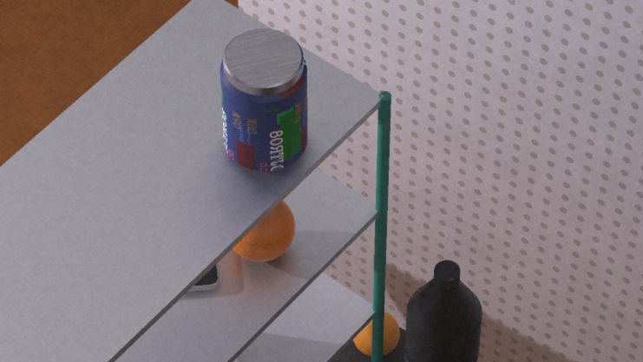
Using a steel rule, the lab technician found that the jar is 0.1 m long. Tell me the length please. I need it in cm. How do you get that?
True size = 10.0 cm (from the question)
There's nothing to calculate: the length is 10.0 cm.
